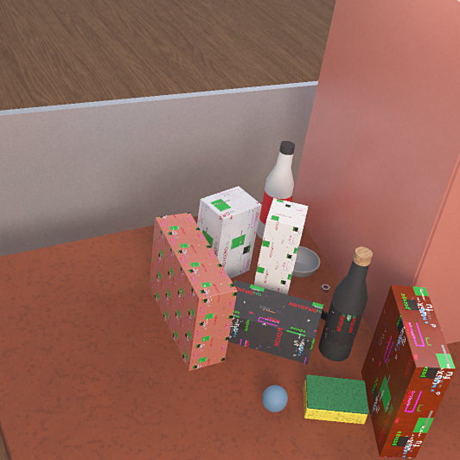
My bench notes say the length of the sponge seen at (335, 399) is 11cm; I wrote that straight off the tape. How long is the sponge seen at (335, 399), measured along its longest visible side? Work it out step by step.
True size ~ 11.0 cm (given)
So the length is 11.0 cm.
